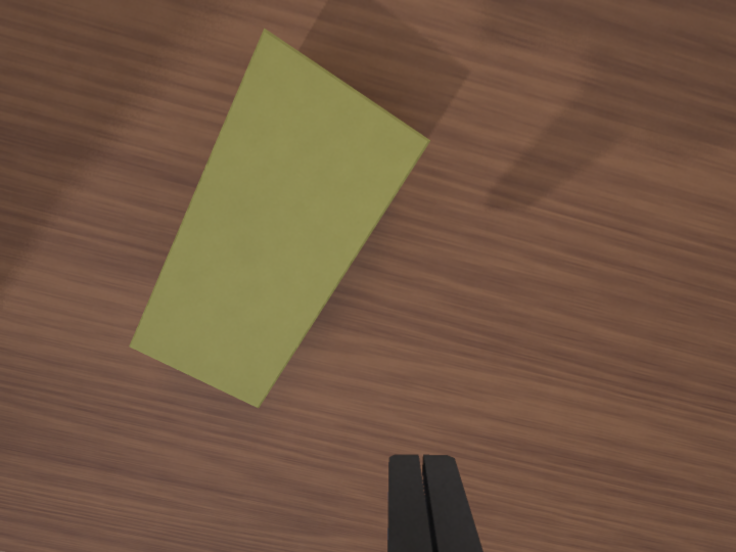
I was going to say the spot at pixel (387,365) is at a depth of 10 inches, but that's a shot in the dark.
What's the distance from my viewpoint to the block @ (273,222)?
Seen from the camera, the block @ (273,222) lies at a depth of 4.3 inches.
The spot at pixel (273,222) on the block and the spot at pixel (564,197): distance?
Measured in 3D, the distance from the spot at pixel (273,222) on the block to the spot at pixel (564,197) is 4.2 inches.
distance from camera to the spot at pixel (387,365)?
The camera is separated from the spot at pixel (387,365) by 6.9 inches.
